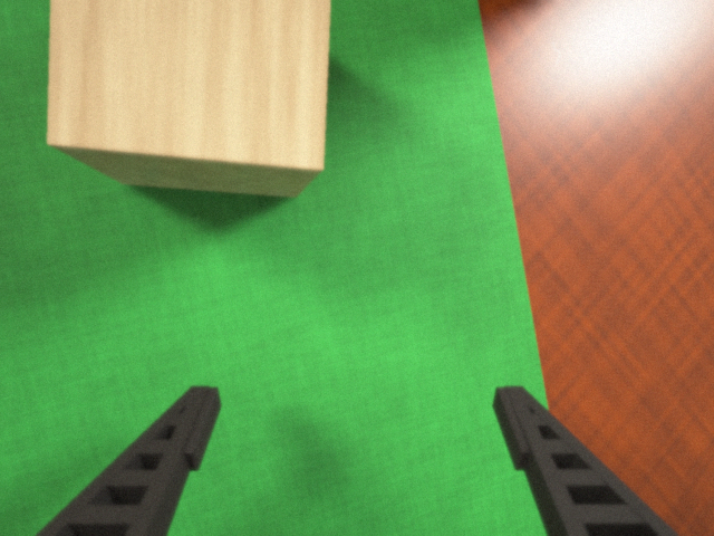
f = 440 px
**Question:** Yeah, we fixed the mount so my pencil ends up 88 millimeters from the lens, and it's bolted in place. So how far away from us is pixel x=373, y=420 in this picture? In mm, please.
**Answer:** 141

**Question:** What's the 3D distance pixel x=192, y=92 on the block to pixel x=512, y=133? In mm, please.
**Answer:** 110

